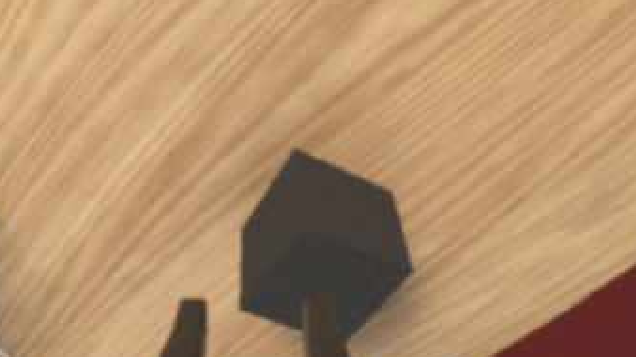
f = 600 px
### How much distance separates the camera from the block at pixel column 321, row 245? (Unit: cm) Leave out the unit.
19.7

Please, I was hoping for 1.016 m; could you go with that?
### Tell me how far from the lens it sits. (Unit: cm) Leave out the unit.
19.7

